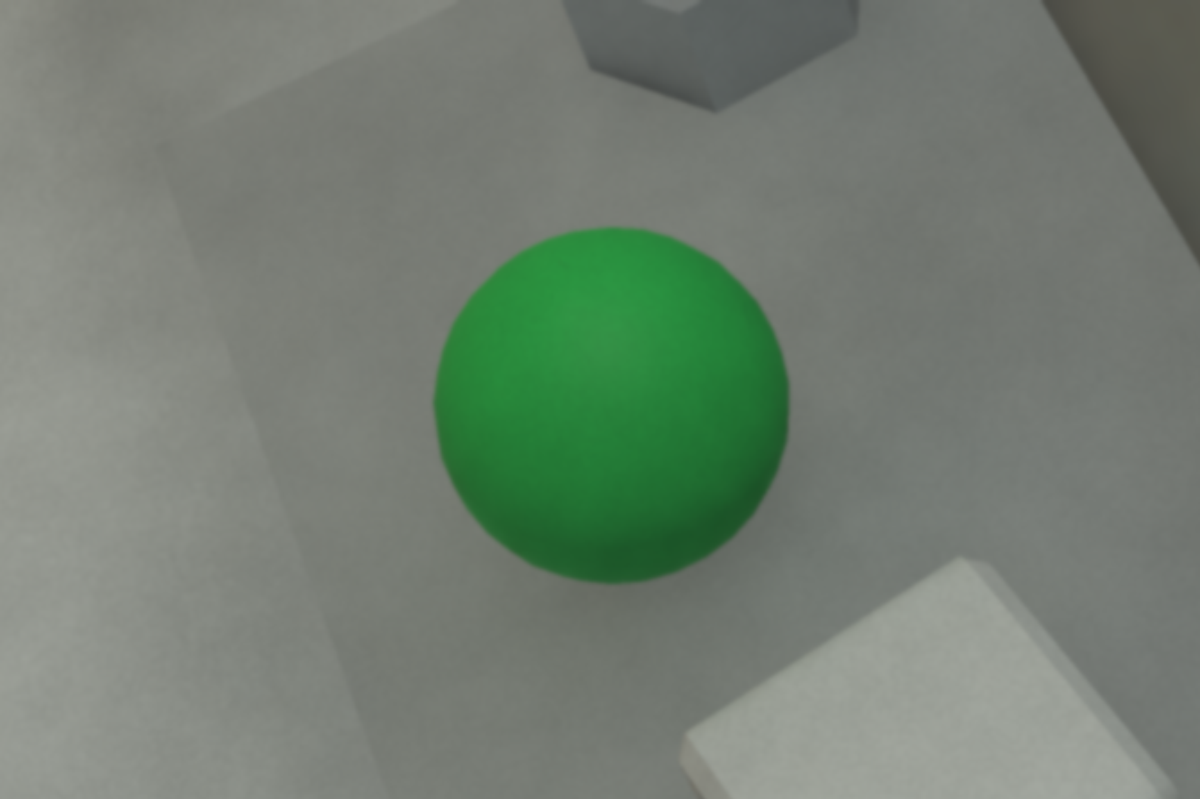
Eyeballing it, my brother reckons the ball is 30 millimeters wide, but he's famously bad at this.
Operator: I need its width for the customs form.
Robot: Somewhere near 42 millimeters.
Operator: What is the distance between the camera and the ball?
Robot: About 335 millimeters from the camera.
